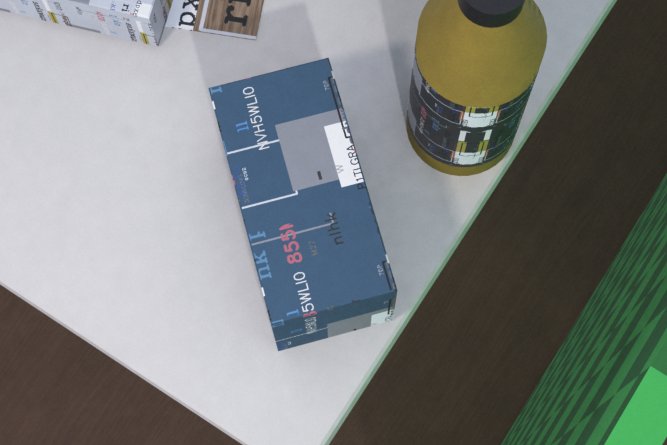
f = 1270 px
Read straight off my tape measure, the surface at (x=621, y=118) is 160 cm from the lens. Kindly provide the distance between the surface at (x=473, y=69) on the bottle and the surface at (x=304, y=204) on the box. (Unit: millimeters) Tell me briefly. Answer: Straight line: 105 millimeters.
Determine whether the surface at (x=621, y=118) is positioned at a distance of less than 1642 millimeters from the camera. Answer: yes
